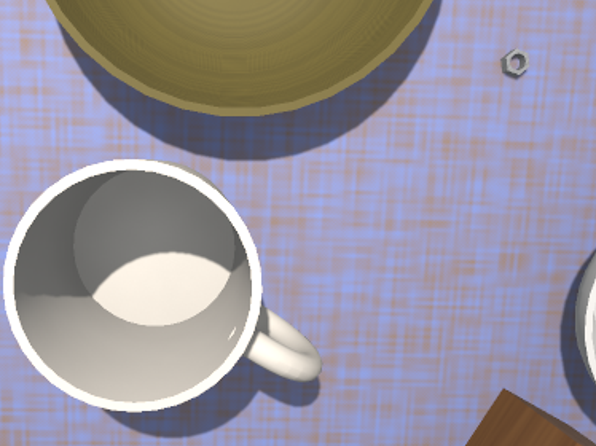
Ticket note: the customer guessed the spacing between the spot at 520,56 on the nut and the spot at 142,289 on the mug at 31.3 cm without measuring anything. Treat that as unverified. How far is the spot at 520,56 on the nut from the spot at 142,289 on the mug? 19.3 cm
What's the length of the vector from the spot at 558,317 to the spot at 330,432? 11.9 cm
